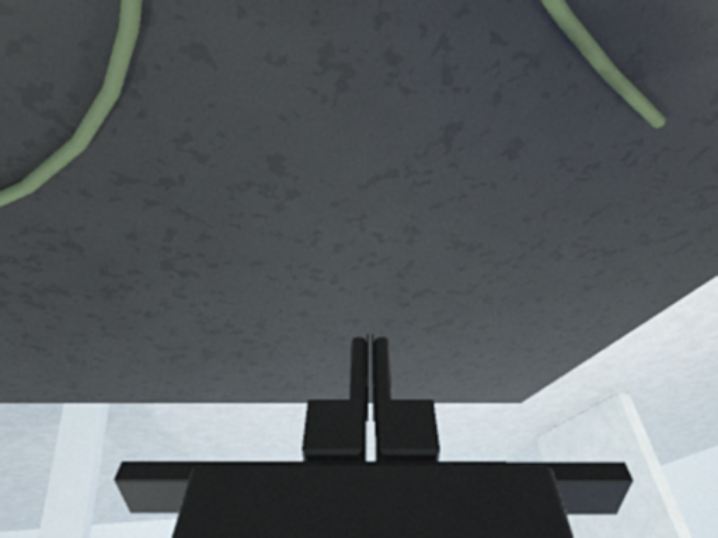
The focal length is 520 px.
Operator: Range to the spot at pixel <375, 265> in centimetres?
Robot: Roughly 33.8 cm.
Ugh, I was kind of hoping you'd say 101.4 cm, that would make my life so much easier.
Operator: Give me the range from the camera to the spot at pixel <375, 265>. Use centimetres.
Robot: It's roughly 33.8 cm from the lens.
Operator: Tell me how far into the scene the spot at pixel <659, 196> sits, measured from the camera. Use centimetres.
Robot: 31.7 cm, roughly.
